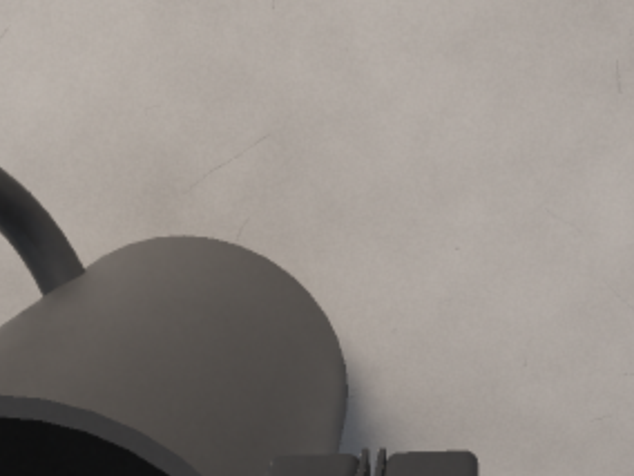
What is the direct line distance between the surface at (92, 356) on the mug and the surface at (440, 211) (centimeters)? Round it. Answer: 11 cm
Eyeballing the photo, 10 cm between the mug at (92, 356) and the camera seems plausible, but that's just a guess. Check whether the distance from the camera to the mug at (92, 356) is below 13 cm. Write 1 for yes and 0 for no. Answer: 0
